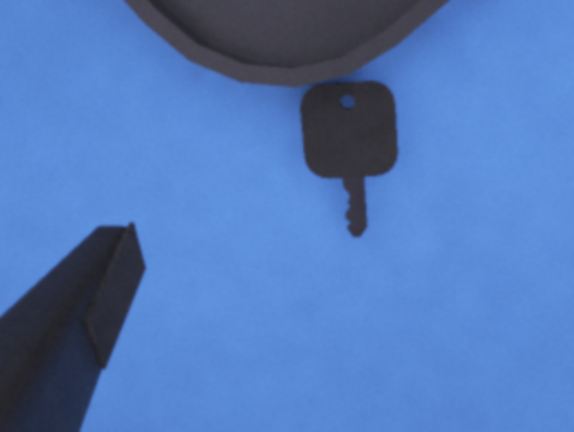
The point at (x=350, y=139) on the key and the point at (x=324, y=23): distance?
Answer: 3.3 centimetres.
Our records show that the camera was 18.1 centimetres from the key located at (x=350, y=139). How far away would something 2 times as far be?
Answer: 36.2 centimetres.
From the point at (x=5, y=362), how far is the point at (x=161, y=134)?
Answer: 9.9 centimetres.
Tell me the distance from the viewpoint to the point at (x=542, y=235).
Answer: 18.4 centimetres.
